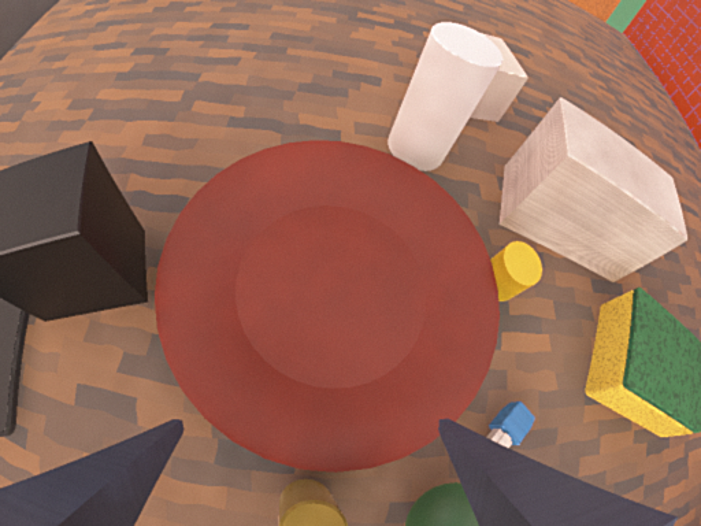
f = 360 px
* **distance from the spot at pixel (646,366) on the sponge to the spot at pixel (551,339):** 6.7cm.
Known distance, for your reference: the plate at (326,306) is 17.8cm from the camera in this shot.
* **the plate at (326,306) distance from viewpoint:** 17.8cm.
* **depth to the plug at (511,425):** 15.9cm.
